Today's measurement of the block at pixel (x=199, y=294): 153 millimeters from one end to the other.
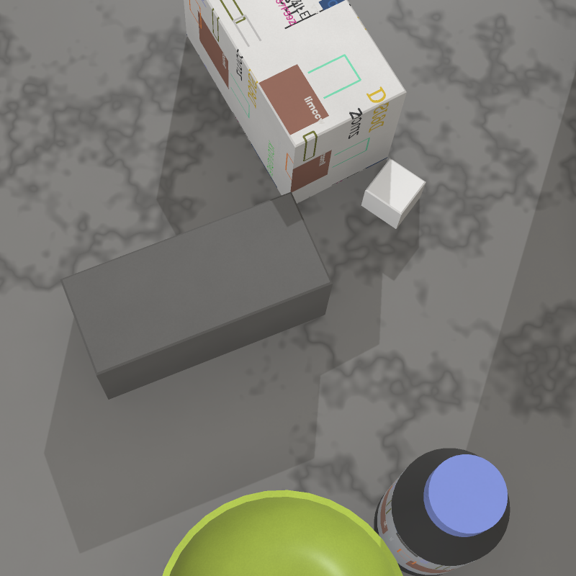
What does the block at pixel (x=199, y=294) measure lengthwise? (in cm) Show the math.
Physical span = 15.3 cm (from the question)
No estimate is needed, so the answer is 15.3 cm.
